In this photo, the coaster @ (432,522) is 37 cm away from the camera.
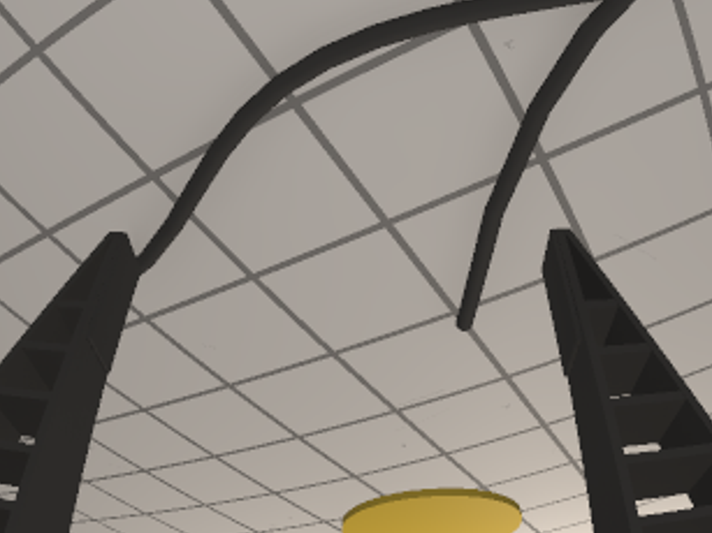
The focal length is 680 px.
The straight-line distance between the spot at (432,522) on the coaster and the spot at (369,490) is 5 cm.
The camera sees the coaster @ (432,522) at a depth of 37 cm.
